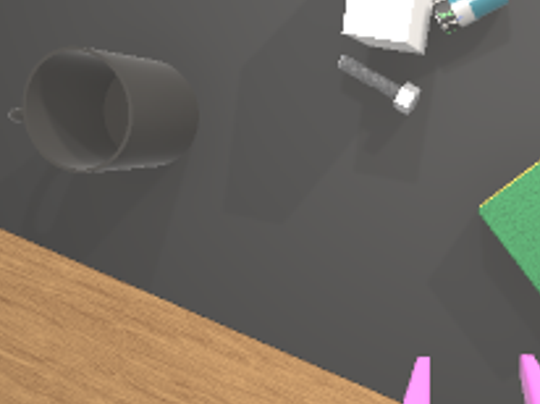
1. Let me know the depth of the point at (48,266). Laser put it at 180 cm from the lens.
Using the given value, 180 cm.
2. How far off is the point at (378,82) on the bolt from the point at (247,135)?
Straight line: 12.8 cm.
